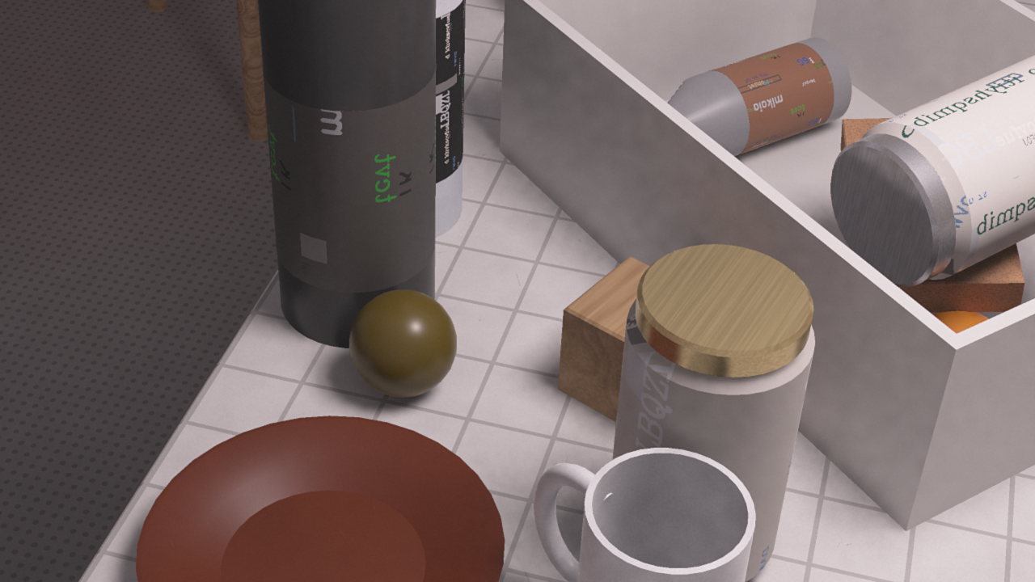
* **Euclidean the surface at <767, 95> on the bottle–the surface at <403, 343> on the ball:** 32.2 centimeters
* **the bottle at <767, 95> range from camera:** 100.9 centimeters
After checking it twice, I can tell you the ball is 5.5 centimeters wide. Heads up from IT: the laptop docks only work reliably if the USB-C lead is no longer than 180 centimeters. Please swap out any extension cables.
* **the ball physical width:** 5.5 centimeters
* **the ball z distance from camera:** 82 centimeters
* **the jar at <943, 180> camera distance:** 76.8 centimeters
